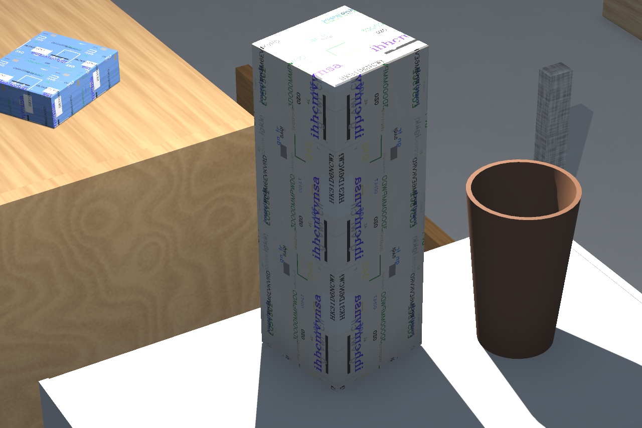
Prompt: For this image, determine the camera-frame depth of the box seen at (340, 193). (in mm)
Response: 1014

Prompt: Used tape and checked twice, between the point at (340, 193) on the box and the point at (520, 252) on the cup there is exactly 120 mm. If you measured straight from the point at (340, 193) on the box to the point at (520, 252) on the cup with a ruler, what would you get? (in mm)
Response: 120

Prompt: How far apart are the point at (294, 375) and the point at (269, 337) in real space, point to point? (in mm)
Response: 33

